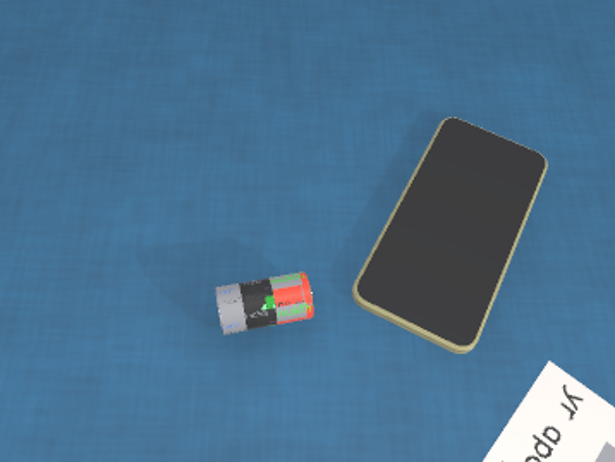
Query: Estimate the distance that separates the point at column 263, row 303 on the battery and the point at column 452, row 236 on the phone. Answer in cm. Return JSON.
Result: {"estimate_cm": 12.6}
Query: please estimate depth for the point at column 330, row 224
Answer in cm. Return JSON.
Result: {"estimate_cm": 40.1}
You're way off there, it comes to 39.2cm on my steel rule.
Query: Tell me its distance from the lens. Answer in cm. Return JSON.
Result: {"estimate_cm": 39.2}
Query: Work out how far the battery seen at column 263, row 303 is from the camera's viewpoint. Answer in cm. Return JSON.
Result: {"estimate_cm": 33.6}
